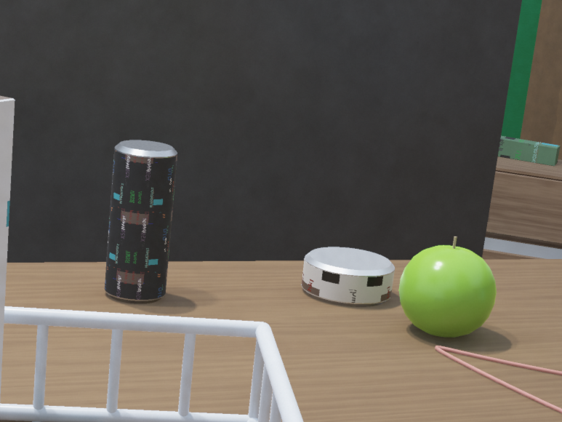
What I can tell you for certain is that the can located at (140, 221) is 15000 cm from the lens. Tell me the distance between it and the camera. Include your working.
15000 cm can't be right, so I'll go by the picture.
Real span ~ 5.3 cm
Opposite edges: (109, 219), (171, 224)
Apparent span = sqrt((171 - 109)**2 + (224 - 219)**2) = 62 px
Focal length ~ 1270 px
Distance = focal length * real span / apparent span = 1270 * 5.3 / 62 = 108.6 cm
